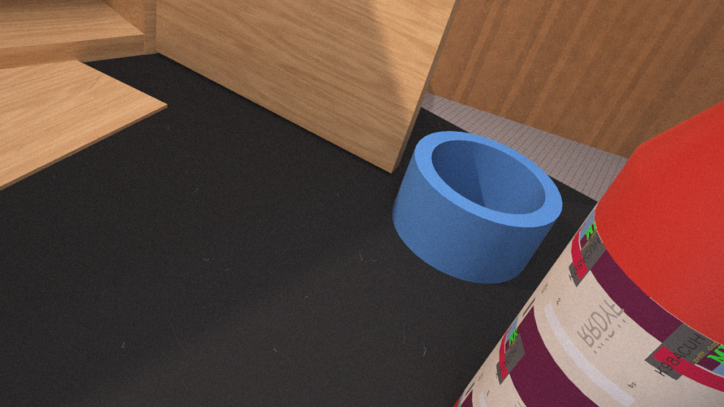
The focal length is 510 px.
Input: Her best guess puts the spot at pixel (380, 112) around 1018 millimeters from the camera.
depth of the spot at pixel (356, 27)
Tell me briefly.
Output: Looks like 334 millimeters.
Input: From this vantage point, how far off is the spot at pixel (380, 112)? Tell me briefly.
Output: Looks like 355 millimeters.
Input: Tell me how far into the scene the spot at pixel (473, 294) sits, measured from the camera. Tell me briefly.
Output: About 303 millimeters.
